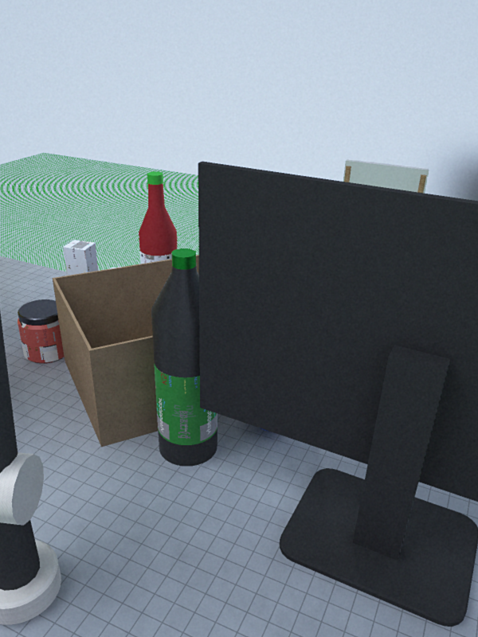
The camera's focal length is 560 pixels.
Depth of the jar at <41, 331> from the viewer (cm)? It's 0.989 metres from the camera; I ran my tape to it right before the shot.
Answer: 98.9 centimetres
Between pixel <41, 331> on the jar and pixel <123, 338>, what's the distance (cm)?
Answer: roughly 15.1 centimetres
